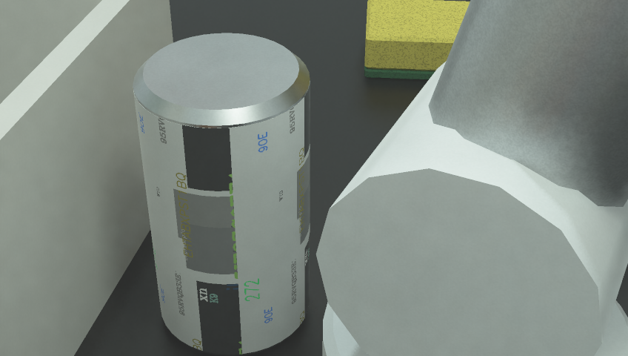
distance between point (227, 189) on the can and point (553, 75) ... 5.3 inches
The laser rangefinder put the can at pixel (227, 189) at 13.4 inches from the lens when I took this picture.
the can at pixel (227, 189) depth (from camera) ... 13.4 inches
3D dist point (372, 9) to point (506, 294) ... 13.8 inches
